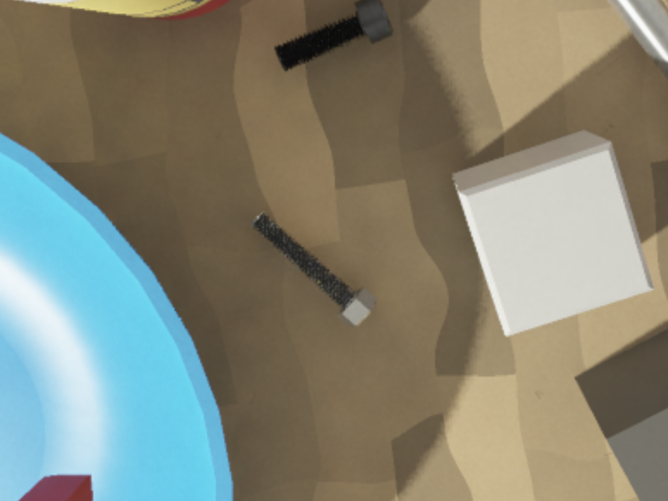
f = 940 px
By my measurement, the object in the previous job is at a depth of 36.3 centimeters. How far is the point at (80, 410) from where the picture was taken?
21.6 centimeters

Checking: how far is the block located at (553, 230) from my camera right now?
17.4 centimeters

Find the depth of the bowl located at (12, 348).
21.4 centimeters

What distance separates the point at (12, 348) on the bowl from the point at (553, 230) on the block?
12.2 centimeters

